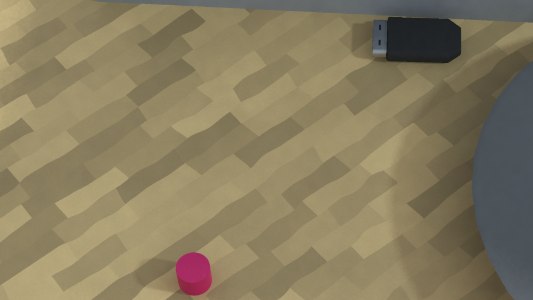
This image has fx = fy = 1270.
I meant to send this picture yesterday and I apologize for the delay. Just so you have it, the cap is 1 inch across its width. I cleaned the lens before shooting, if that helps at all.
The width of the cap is 1 inch.
